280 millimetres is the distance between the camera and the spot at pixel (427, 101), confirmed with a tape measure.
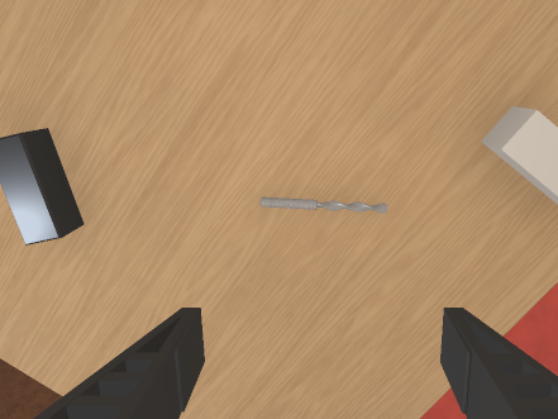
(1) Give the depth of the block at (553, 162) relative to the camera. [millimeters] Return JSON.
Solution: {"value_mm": 250}
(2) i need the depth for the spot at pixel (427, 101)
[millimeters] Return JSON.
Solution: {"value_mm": 280}
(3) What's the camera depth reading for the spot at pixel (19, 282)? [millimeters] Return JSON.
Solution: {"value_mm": 359}
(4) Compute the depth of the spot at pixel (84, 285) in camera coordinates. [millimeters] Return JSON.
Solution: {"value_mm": 354}
